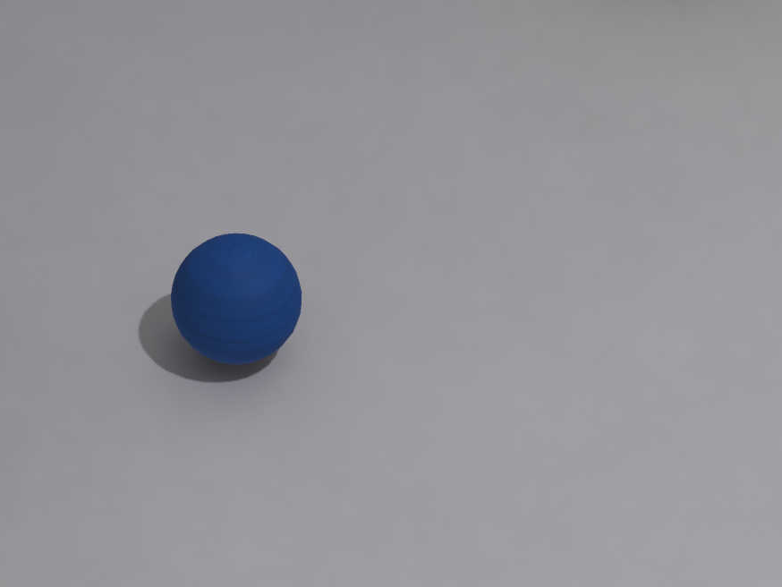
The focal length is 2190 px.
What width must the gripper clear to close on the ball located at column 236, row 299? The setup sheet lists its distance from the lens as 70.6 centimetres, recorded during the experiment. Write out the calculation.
Depth ~ 70.6 cm, as given
Edges: (171, 299), (301, 299)
Apparent size = 301 - 171 = 130 px
Real size = depth * apparent size / focal length = 70.6 * 130 / 2190 = 4.2 cm
